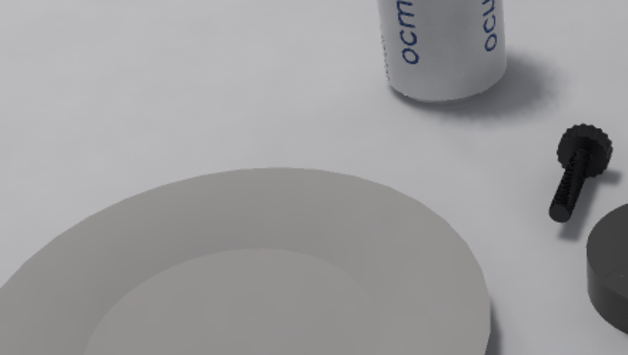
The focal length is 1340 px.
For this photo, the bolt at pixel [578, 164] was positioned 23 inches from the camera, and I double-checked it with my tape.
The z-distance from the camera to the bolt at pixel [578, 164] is 23 inches.
